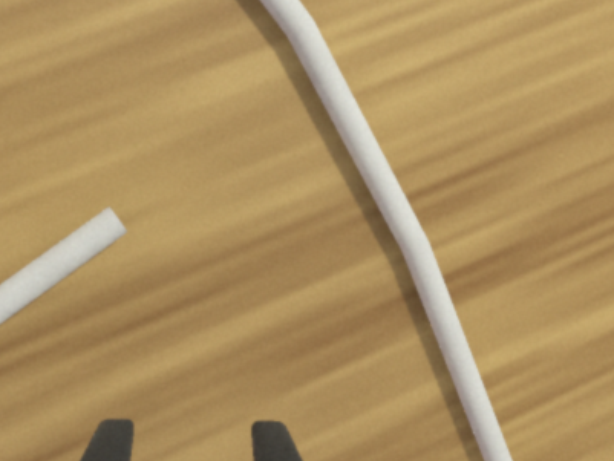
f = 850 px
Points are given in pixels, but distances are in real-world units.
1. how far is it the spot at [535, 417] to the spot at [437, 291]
4 centimetres
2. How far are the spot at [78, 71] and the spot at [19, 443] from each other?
6 centimetres
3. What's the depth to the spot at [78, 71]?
13 centimetres
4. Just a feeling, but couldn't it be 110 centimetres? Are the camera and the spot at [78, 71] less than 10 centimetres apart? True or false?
false
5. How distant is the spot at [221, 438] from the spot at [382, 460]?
3 centimetres
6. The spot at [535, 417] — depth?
18 centimetres
